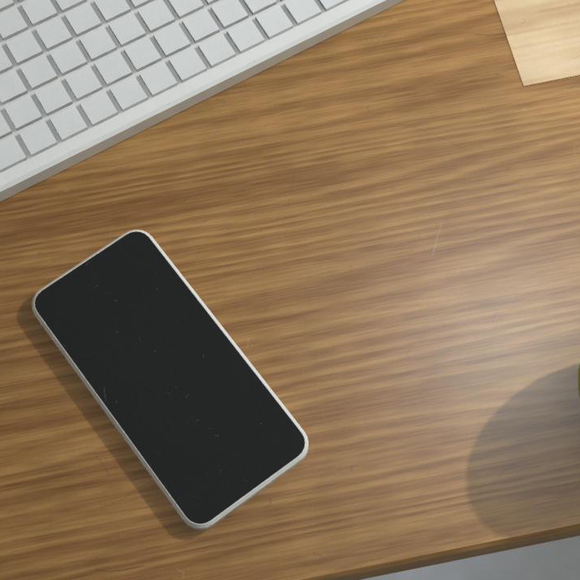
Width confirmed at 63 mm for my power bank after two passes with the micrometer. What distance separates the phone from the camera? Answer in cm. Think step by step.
Actual size ≈ 7.6 cm
Endpoints: (110, 419), (228, 334)
Apparent size = √((228 - 110)² + (419 - 334)²) = 145 px
Focal length ≈ 1270 px
Depth = focal length × actual size / apparent size = 1270 × 7.6 / 145 = 66.6 cm
